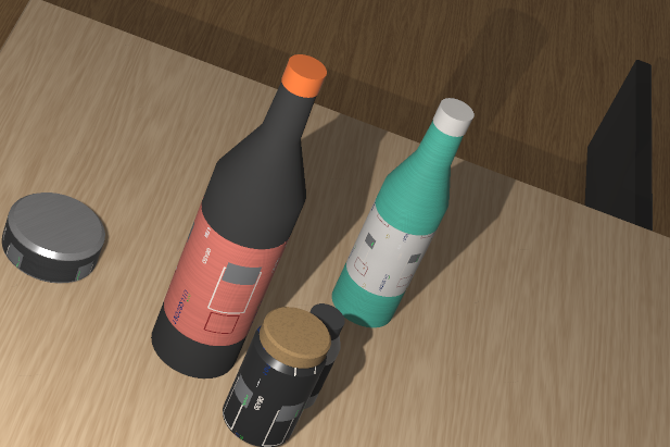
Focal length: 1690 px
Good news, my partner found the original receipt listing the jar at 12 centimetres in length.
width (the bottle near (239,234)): 8 centimetres.
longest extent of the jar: 12 centimetres.
